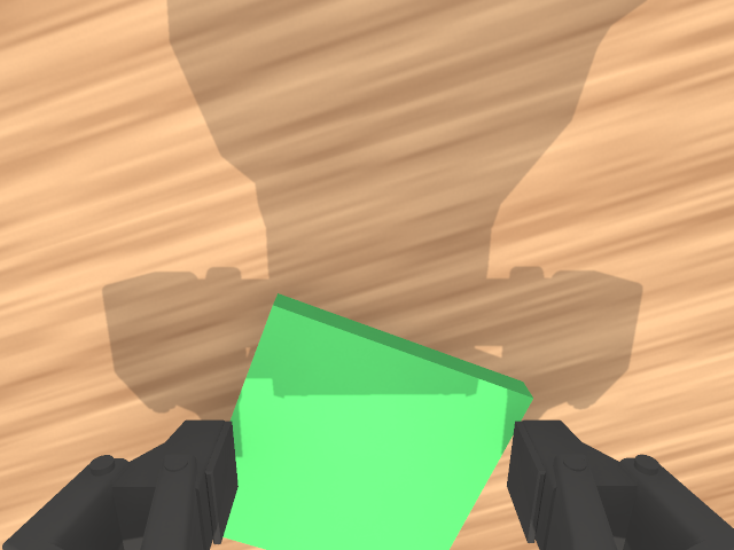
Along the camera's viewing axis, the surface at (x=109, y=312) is 13 cm out.
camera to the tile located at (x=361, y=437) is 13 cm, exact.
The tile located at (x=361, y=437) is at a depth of 13 cm.
